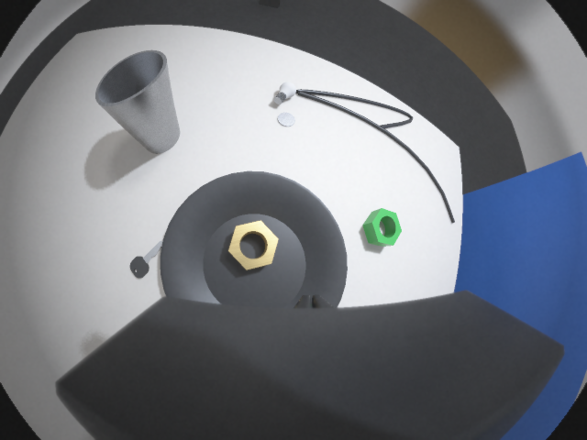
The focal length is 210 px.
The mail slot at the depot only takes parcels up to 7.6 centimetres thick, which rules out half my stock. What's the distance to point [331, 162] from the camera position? 23.5 centimetres
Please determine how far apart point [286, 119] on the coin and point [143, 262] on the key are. 22.3 centimetres
